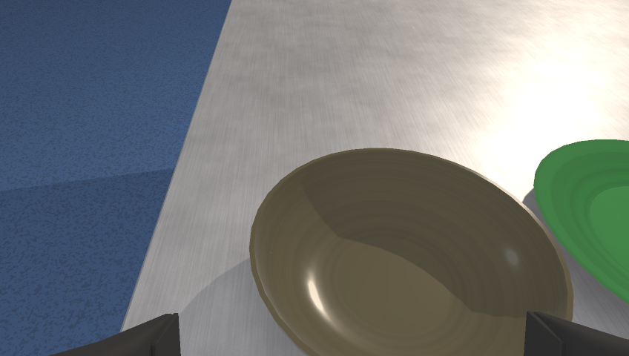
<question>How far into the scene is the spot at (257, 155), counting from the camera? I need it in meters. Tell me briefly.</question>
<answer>Somewhere near 0.386 m.</answer>
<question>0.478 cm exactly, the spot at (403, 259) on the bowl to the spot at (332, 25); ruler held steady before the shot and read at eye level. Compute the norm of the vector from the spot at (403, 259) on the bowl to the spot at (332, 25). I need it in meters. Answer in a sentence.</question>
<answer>About 0.478 m, going by the photo. Is 0.478 cm a typo?</answer>
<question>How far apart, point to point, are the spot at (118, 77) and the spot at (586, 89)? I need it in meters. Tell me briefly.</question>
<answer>Around 1.806 m, point to point.</answer>
